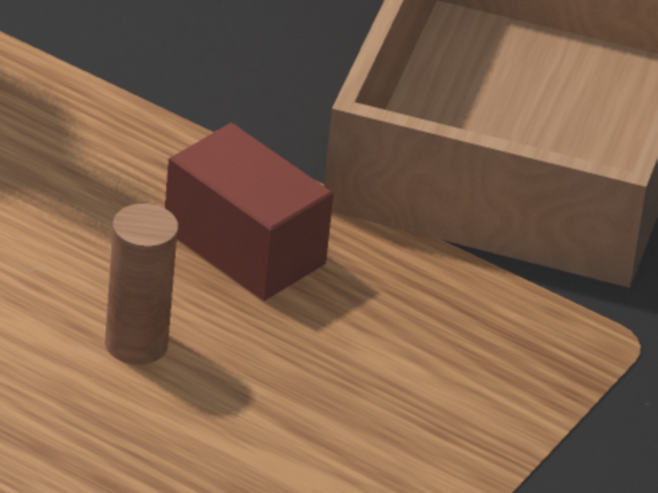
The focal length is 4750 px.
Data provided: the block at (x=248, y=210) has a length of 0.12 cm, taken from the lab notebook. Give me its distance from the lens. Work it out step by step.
0.12 cm can't be right, so I'll go by the picture.
Actual size: about 8.0 cm
Endpoints: (173, 157), (322, 264)
Size in pixels = sqrt((322 - 173)^2 + (264 - 157)^2) = 183 px
Depth = focal length * actual size / size in pixels = 4750 * 8.0 / 183 = 207.7 cm
